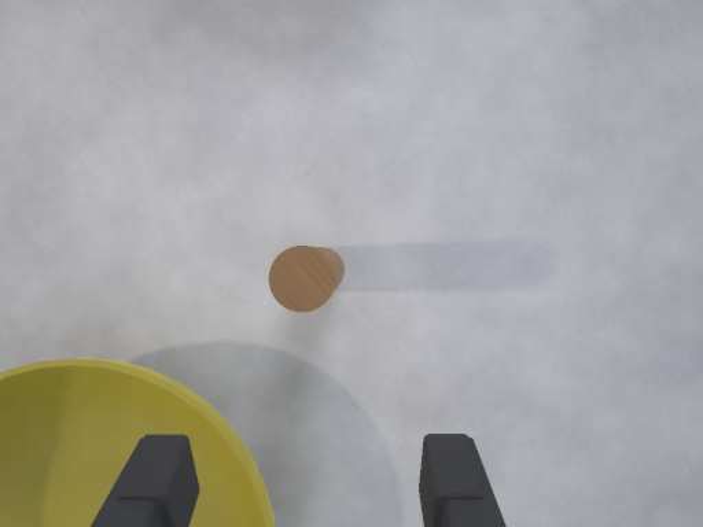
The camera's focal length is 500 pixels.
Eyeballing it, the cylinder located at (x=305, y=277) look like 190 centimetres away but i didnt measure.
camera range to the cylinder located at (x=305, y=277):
18.2 centimetres
